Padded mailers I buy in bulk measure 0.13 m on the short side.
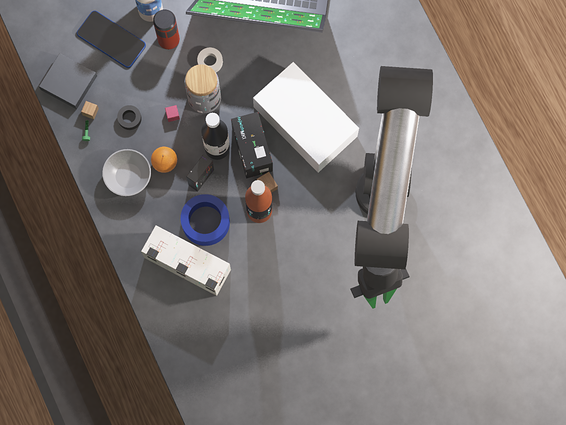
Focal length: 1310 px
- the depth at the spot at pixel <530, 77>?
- 3.81 m
